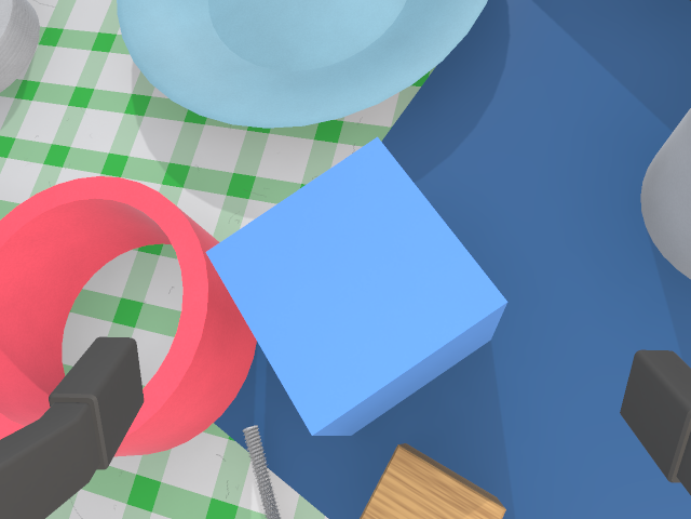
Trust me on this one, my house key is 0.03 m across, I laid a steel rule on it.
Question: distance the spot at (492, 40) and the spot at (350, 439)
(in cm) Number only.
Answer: 17.3

